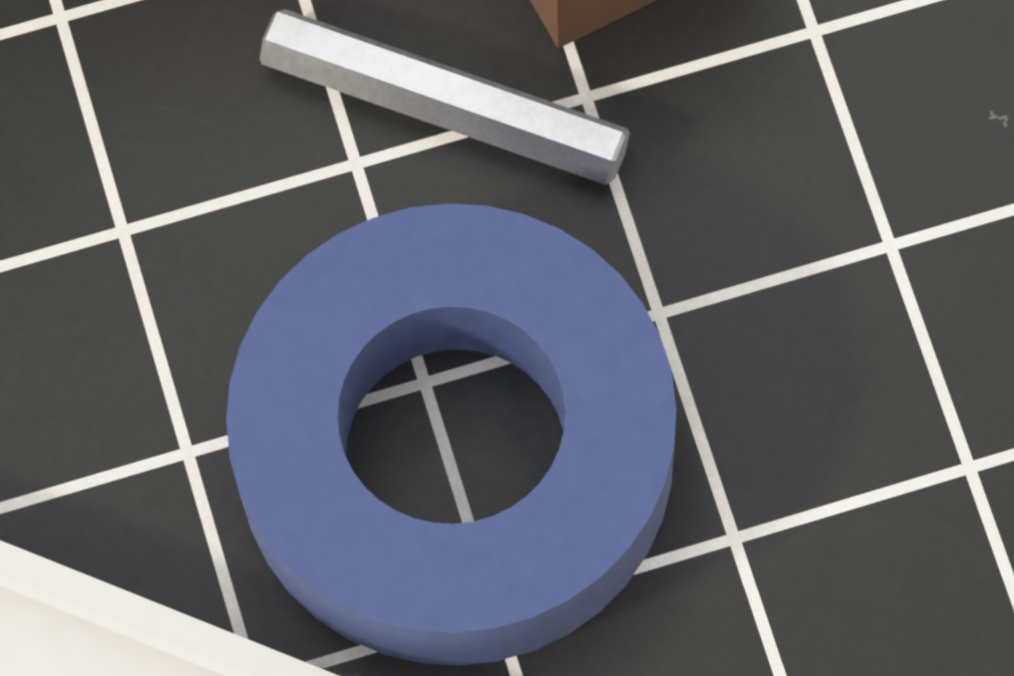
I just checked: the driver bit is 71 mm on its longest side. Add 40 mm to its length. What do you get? 111 mm
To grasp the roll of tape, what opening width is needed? ~79 mm
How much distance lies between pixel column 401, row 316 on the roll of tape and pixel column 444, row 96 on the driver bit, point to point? ~50 mm
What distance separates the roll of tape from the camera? ~670 mm
